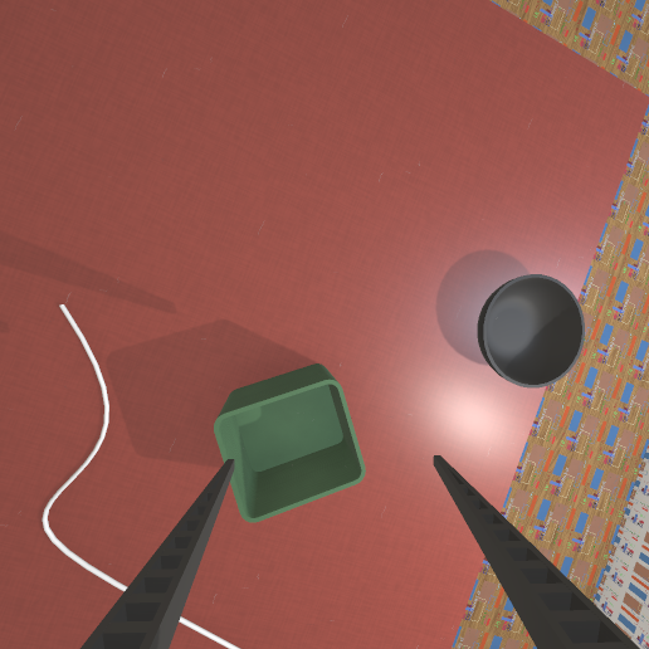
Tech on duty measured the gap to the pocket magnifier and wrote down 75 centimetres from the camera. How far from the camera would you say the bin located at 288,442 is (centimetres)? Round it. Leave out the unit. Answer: 28
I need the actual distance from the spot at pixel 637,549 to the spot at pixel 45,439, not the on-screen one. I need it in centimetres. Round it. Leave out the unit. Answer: 201
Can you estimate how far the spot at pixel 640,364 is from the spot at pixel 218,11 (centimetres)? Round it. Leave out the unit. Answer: 189
